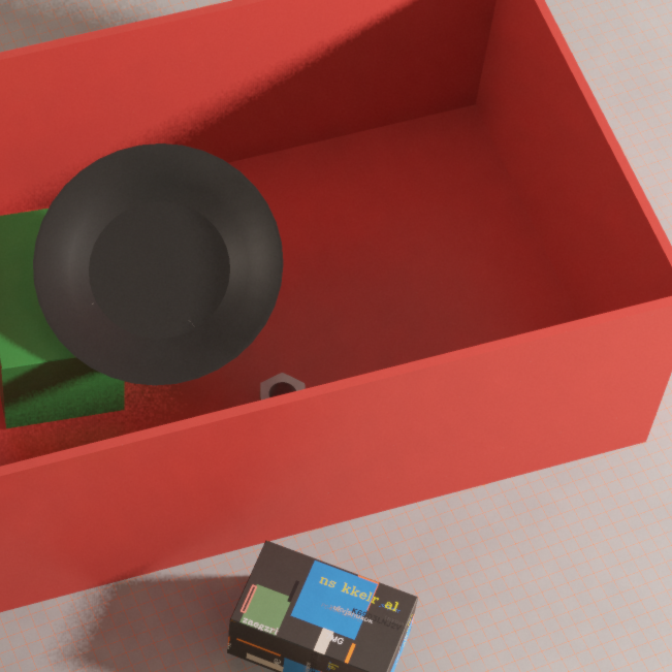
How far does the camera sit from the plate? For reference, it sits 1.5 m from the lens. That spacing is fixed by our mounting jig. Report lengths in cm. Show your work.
Depth ≈ 150.0 cm (your figure)
No estimate is needed, so the answer is 150.0 cm.
